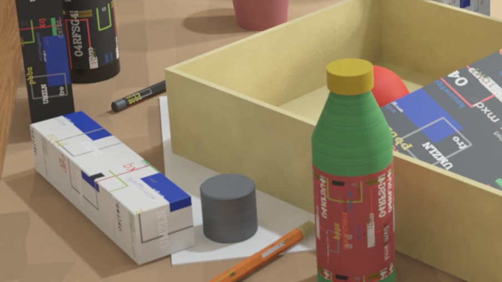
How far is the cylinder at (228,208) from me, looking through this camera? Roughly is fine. About 97 cm.
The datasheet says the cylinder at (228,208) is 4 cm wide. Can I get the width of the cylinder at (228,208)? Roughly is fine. 4 cm.
